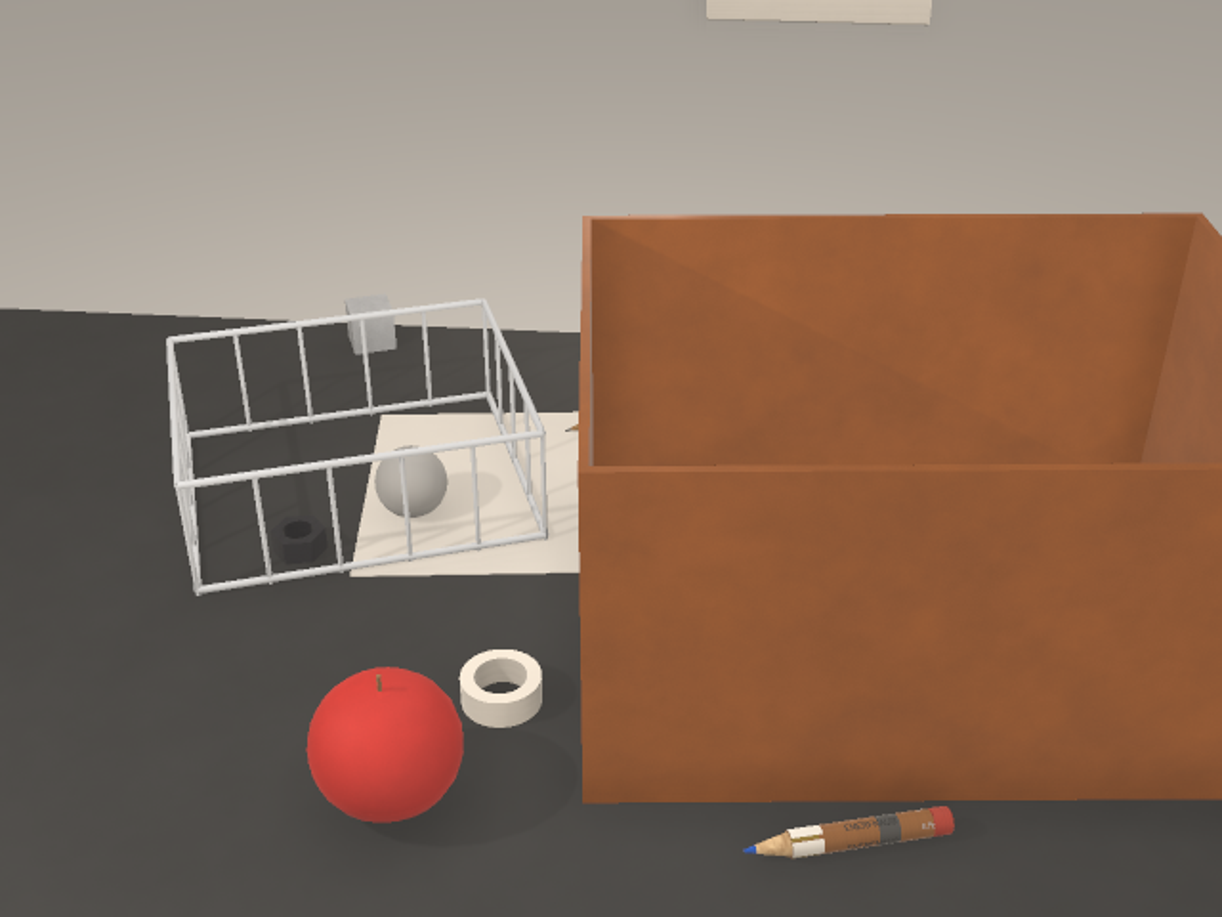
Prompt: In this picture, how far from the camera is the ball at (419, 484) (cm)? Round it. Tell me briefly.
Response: I'd estimate 103 centimeters.

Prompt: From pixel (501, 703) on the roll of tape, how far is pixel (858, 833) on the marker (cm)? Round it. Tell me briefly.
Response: My estimate is 22 centimeters.

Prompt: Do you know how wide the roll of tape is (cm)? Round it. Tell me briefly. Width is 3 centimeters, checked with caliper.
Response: It's 3 centimeters.

